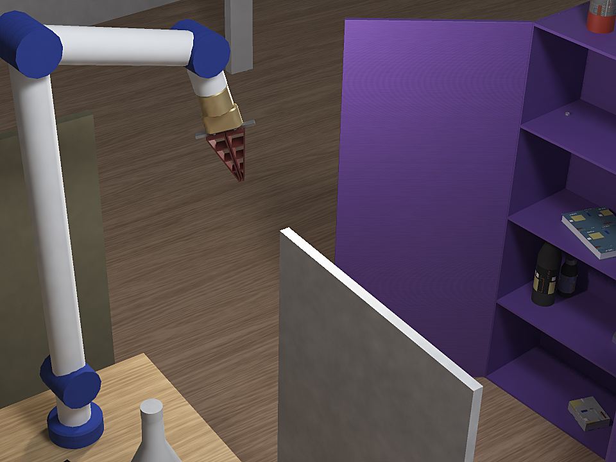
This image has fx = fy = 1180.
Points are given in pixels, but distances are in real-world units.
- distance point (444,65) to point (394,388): 0.92 m
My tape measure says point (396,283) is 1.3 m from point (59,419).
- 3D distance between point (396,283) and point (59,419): 1.3 m
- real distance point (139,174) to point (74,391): 2.3 m
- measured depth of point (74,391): 1.92 m
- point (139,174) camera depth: 4.16 m
